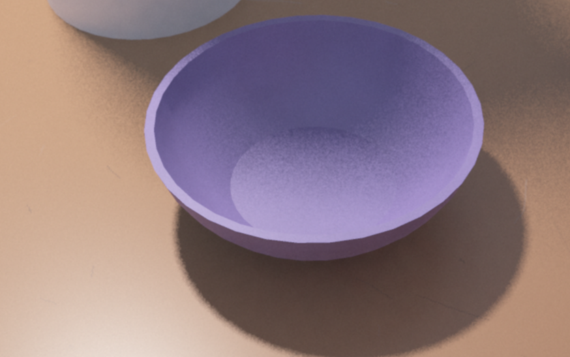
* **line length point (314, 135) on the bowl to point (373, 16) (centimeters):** 7.7
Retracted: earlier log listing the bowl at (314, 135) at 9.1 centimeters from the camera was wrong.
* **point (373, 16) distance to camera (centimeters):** 44.9
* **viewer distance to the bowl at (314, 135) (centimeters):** 39.6
